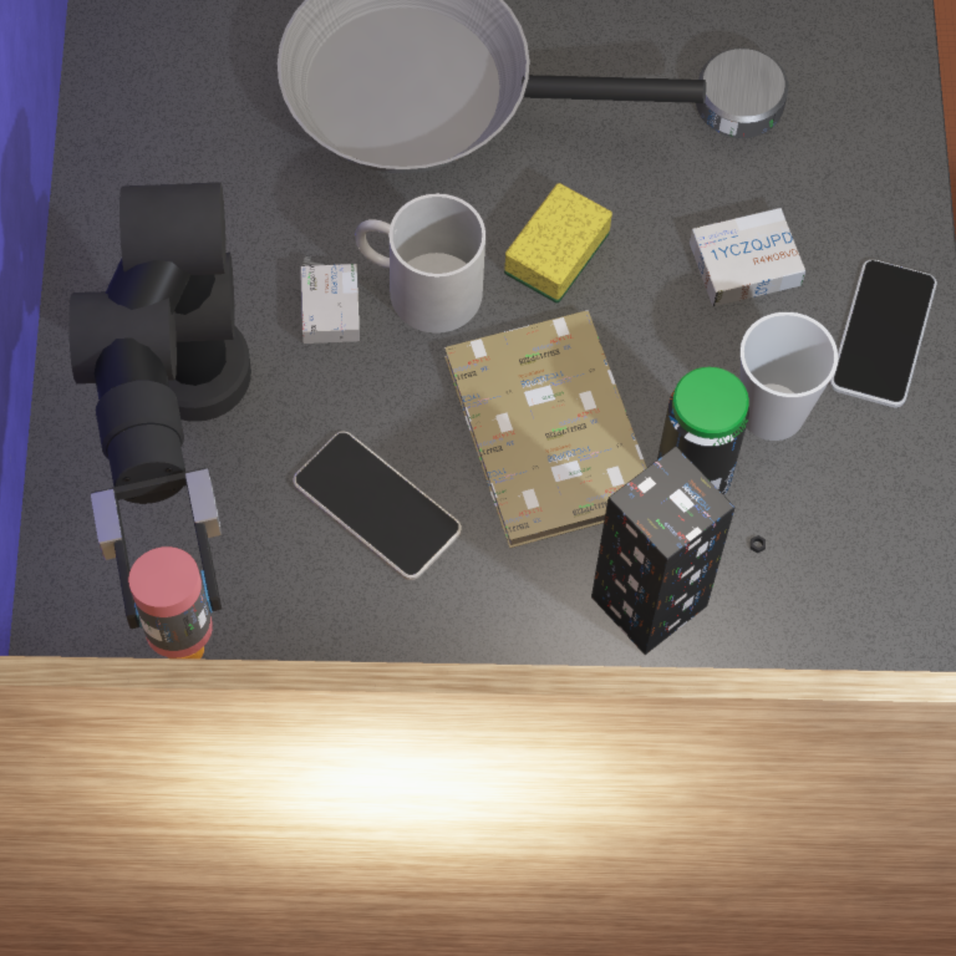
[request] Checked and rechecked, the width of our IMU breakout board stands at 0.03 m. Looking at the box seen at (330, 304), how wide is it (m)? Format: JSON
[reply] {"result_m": 0.05}
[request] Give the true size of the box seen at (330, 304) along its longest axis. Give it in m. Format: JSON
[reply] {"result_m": 0.07}
